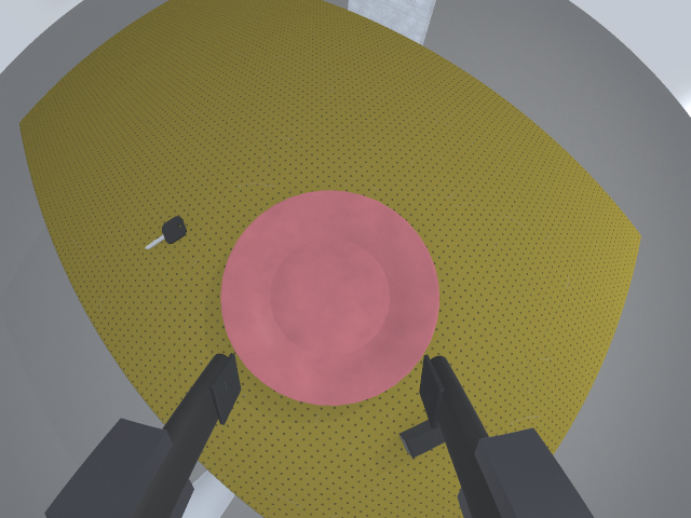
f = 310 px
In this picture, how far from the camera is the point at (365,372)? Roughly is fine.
~26 cm
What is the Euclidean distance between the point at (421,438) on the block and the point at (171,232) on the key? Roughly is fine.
~32 cm
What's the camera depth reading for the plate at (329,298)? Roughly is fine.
~29 cm
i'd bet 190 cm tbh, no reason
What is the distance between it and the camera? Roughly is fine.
~29 cm
